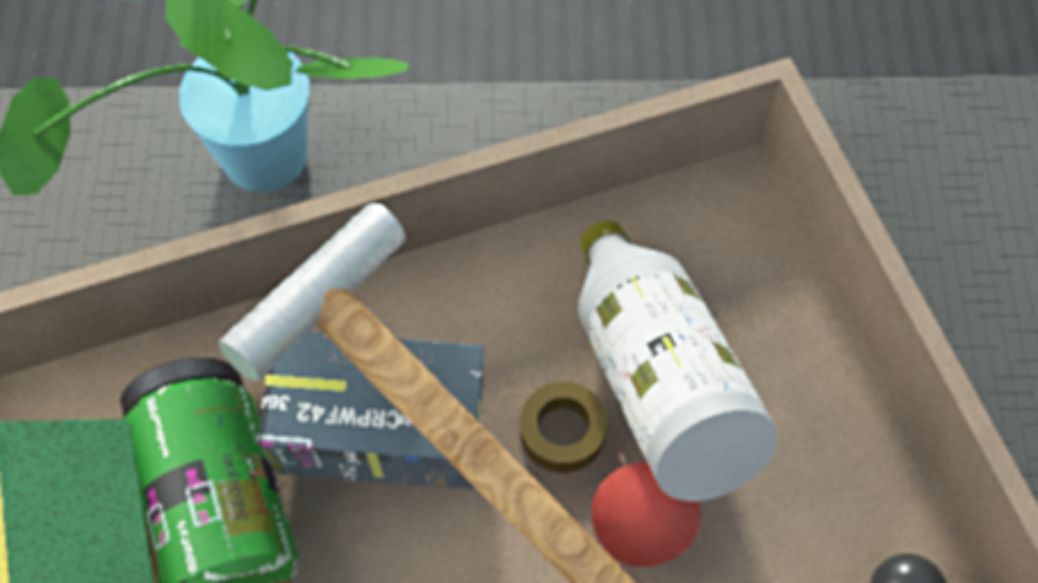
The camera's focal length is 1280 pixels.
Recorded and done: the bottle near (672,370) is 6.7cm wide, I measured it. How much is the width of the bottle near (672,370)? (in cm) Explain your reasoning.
Real size ~ 6.7 cm (as stated)
So the width is 6.7 cm.
